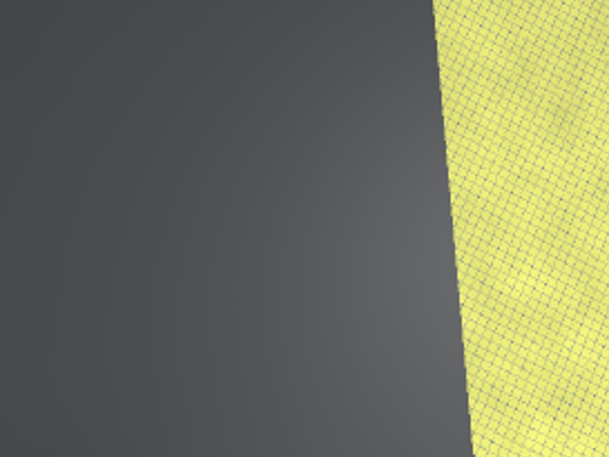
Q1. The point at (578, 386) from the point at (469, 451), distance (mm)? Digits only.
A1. 1002

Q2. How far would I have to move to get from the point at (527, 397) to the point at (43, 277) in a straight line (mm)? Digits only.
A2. 999

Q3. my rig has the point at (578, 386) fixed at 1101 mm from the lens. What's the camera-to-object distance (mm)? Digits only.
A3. 1101

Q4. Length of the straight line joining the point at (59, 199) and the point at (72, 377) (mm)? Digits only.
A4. 19

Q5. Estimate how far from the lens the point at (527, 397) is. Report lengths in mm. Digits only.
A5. 1086

